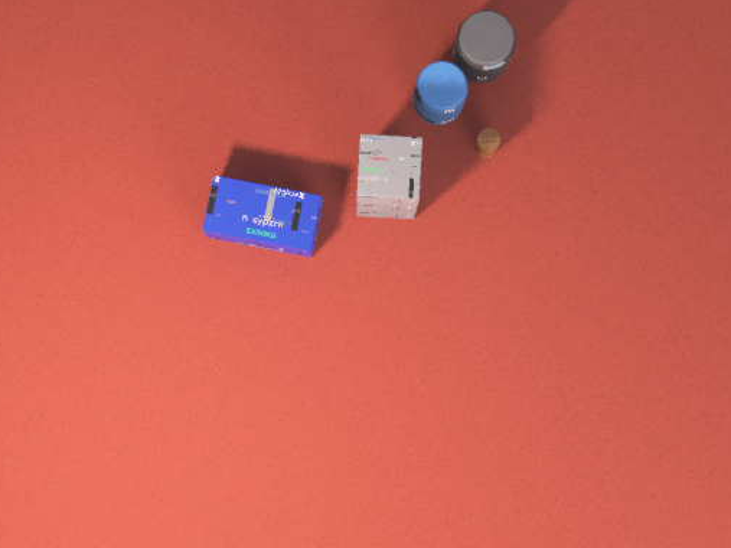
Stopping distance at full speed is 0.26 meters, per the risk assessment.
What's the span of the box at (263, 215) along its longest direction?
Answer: about 0.13 meters
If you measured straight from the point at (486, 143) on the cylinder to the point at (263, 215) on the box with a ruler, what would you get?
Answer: about 0.29 meters
